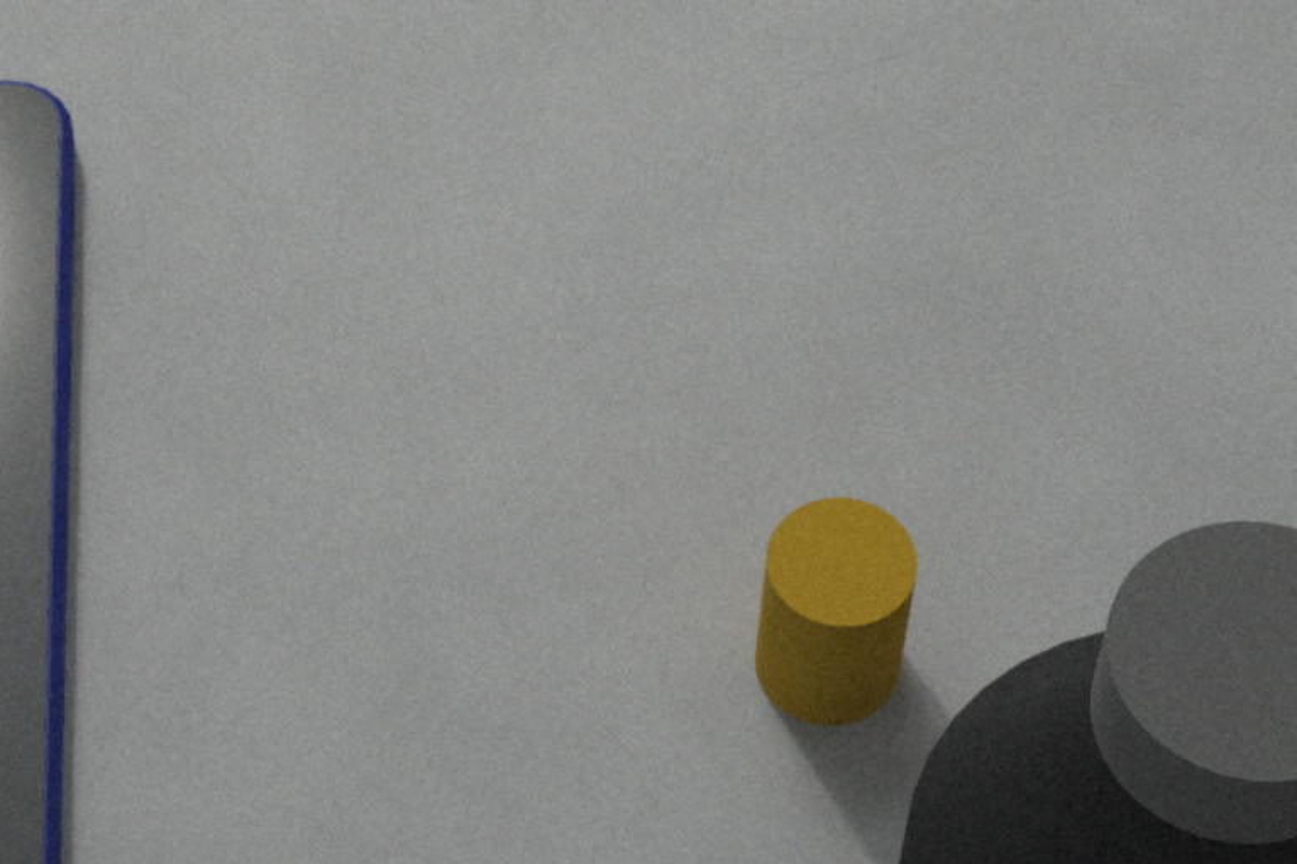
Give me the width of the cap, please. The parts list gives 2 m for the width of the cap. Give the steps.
2 m can't be right, so I'll go by the picture.
Depth ≈ 60.2 cm
Endpoints: (762, 599), (906, 623)
Apparent size = √((906 - 762)² + (623 - 599)²) = 146 px
Focal length ≈ 4480 px
True size = depth × apparent size / focal length = 60.2 × 146 / 4480 = 2.0 cm
